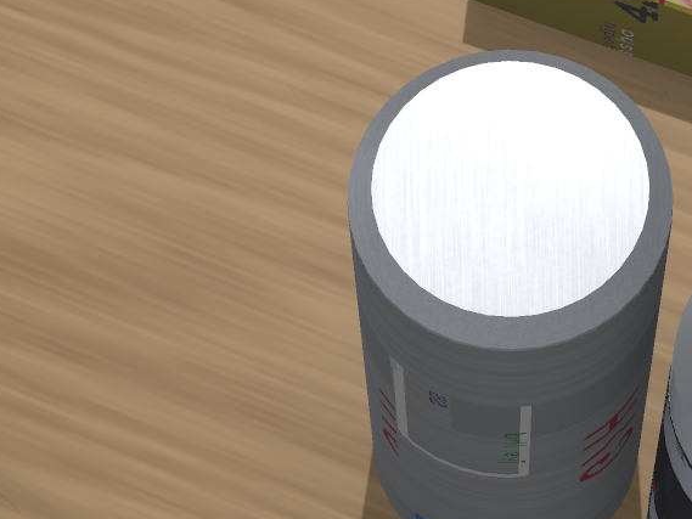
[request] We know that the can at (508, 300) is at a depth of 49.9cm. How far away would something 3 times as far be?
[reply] 149.7cm
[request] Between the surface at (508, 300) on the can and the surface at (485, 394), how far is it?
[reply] Approximately 2.8cm
